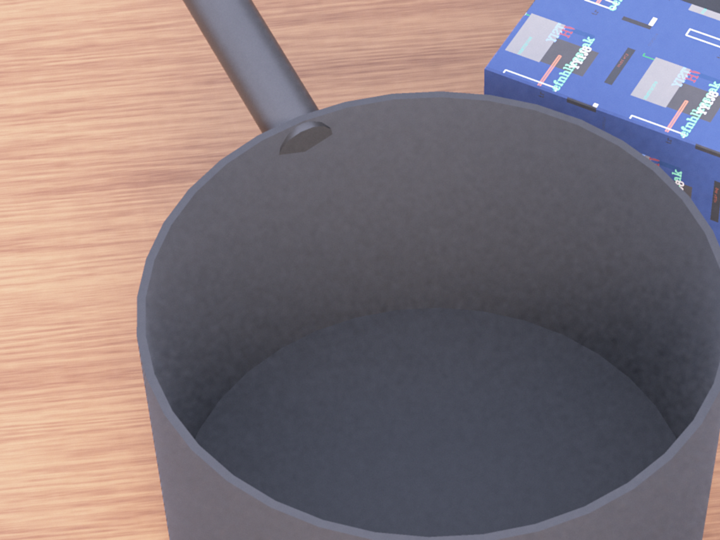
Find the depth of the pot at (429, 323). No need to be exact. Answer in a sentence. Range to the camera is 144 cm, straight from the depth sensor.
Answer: The stated value is 144 cm.
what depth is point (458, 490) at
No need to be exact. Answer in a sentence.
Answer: It's 137 cm away.
